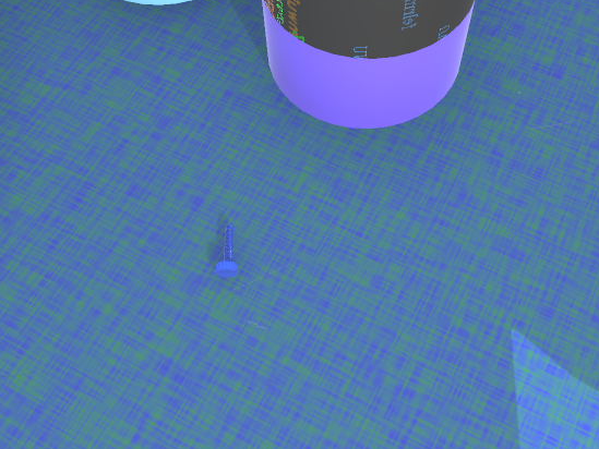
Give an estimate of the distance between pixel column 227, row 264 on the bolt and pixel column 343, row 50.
79 mm.

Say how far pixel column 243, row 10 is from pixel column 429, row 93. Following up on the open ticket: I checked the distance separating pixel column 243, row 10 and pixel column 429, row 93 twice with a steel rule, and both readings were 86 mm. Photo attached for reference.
86 mm.

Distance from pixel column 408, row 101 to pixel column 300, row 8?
56 mm.

